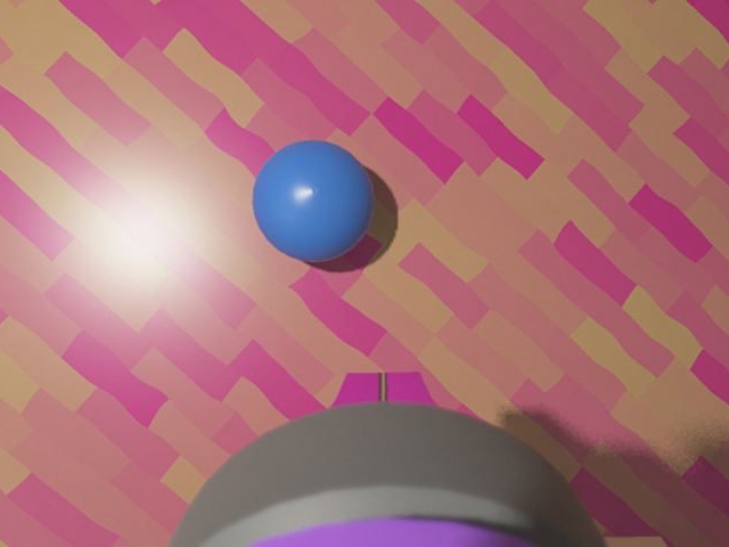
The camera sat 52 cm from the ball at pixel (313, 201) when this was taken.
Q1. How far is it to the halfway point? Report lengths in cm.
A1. 26 cm

